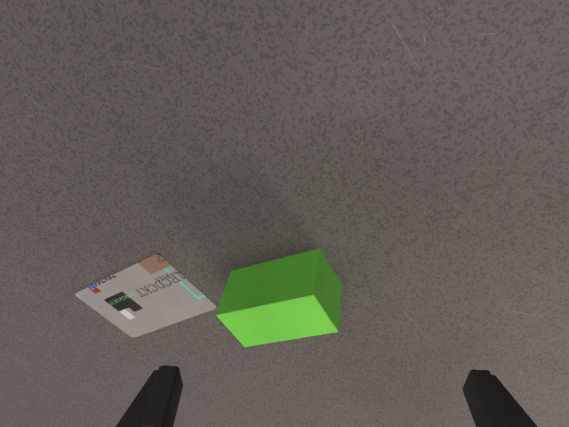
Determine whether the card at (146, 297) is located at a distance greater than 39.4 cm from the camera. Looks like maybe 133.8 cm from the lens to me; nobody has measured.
No.

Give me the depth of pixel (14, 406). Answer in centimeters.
43.2 cm.

